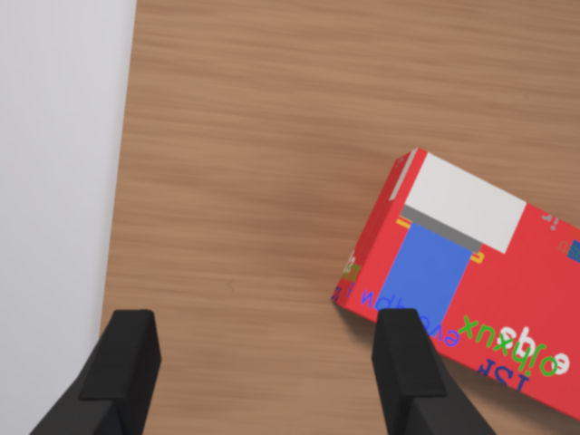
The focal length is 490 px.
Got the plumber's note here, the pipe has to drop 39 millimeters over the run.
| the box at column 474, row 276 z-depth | 231 millimeters |
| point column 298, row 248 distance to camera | 260 millimeters |
